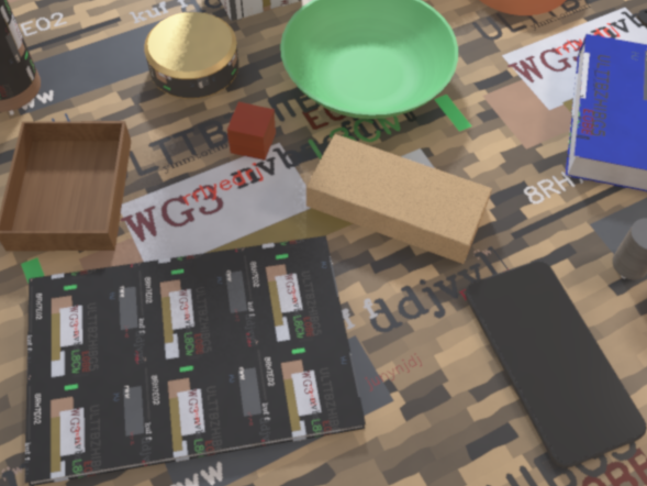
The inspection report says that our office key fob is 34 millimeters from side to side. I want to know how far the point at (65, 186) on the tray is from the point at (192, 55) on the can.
approximately 164 millimeters
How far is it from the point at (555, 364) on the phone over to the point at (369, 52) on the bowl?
approximately 352 millimeters
